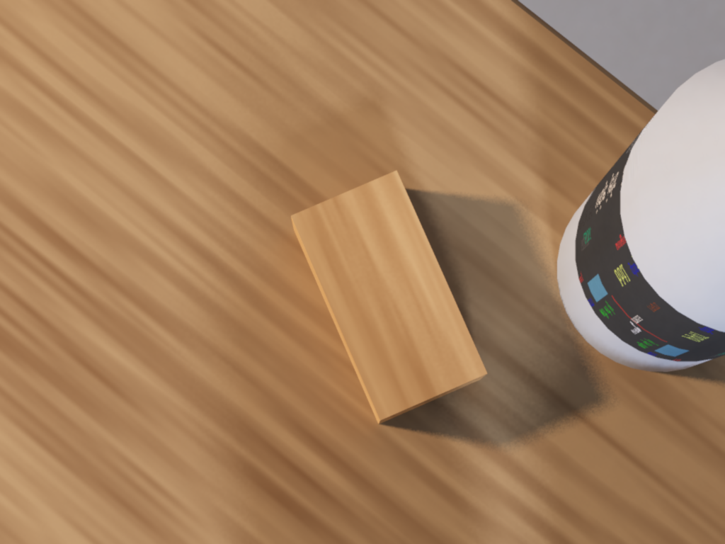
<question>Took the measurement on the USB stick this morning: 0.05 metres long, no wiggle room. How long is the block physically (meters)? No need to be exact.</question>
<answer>close to 0.06 metres</answer>
